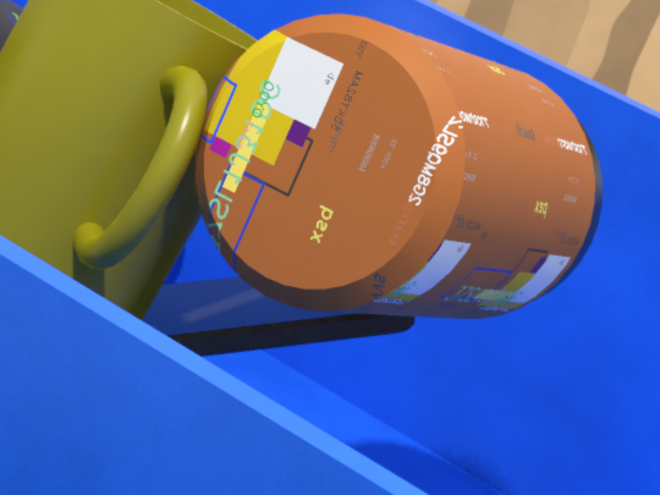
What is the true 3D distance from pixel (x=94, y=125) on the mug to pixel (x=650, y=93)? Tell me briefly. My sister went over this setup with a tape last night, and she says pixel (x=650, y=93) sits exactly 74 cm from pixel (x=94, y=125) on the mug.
From what you told me, 74 cm.

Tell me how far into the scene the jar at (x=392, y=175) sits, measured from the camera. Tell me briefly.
That's 60.3 cm.

